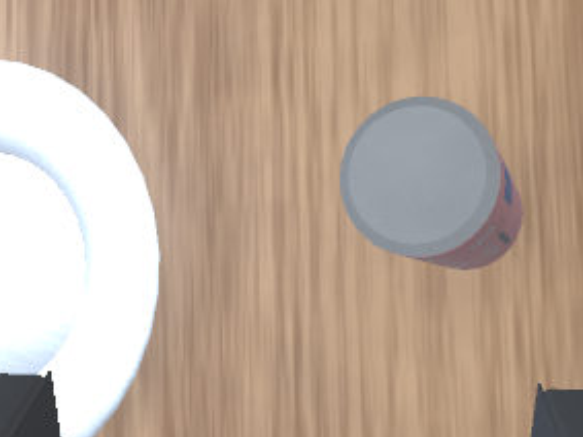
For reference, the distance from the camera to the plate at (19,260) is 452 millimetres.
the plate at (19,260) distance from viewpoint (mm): 452
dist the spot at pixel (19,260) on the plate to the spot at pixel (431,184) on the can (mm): 277
